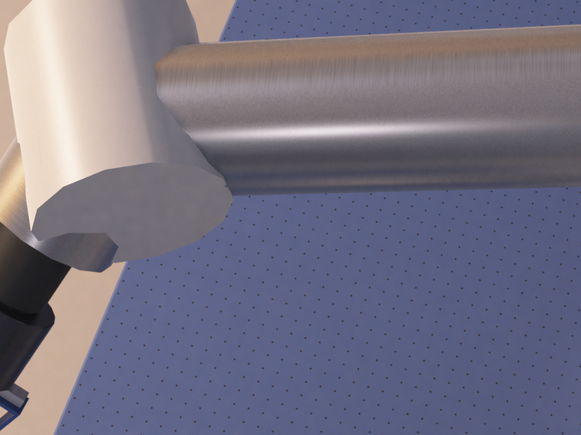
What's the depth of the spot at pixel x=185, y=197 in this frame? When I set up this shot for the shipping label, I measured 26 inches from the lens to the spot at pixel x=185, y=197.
26 inches

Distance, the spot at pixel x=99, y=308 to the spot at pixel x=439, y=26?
26.2 inches

